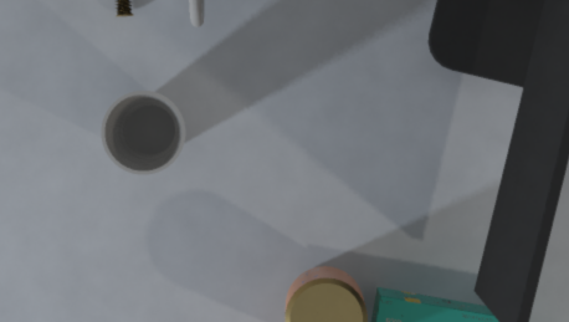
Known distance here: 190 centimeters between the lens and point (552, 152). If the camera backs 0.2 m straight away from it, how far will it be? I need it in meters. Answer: 2.1 m
